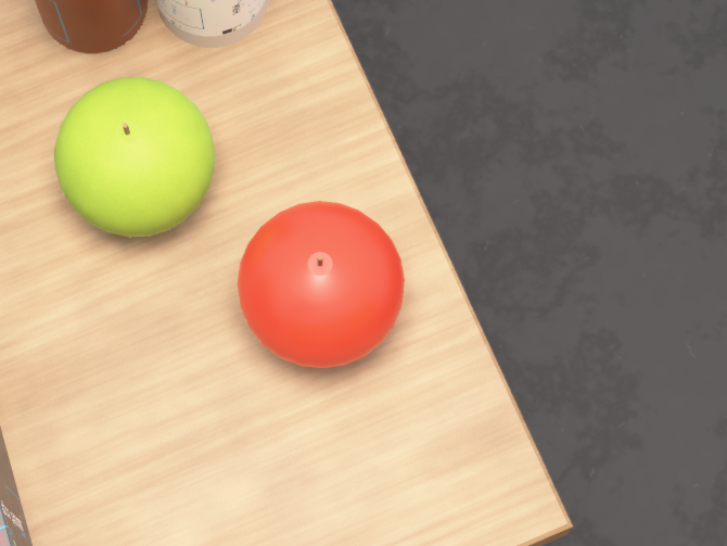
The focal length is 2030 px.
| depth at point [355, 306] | 89.3 cm |
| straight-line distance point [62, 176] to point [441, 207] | 86.3 cm |
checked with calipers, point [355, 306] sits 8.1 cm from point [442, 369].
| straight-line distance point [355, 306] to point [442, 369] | 8.1 cm |
